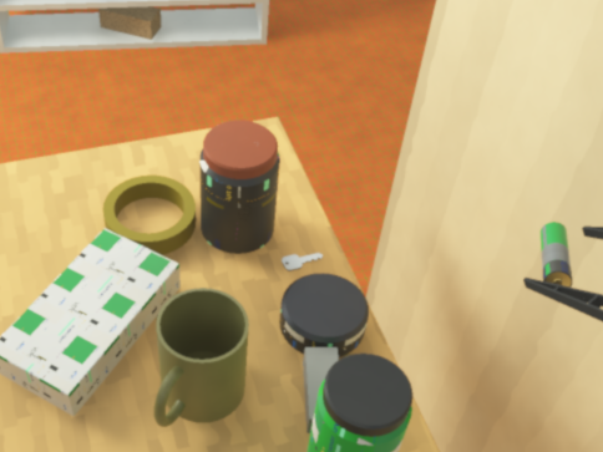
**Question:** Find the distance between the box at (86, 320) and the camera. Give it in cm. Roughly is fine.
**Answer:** Approximately 75 cm

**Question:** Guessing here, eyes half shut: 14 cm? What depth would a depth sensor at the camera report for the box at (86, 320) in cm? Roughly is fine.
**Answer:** Approximately 75 cm

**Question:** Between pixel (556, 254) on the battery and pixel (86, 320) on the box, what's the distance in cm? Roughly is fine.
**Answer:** Approximately 42 cm

